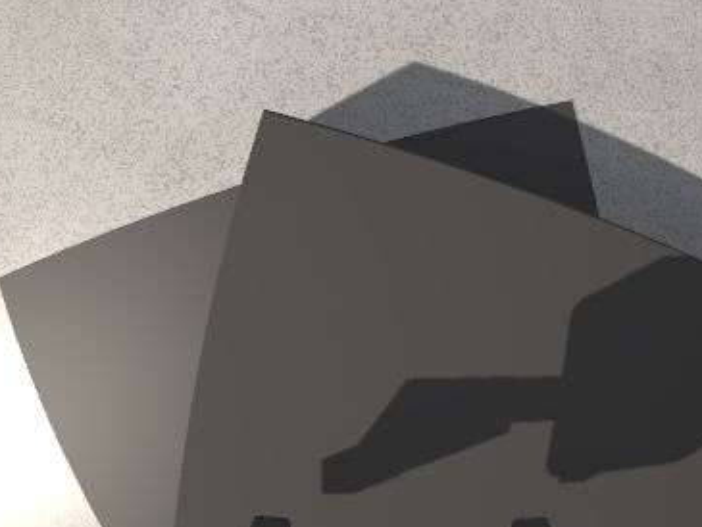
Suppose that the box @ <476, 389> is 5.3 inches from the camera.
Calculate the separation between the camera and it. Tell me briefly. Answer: 5.3 inches.
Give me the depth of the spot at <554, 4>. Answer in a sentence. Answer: It's 6.3 inches away.
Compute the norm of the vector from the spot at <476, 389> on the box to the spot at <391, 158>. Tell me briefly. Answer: 2.6 inches
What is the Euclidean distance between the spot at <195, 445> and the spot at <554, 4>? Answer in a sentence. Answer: It comes to 7.5 inches.
